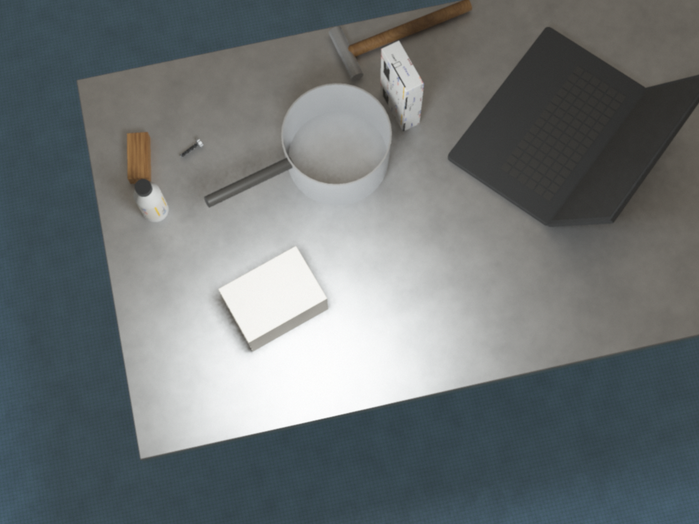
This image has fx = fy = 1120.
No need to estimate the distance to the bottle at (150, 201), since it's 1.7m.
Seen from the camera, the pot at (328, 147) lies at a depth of 1.81m.
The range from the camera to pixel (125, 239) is 1.77m.
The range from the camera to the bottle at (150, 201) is 1.7m.
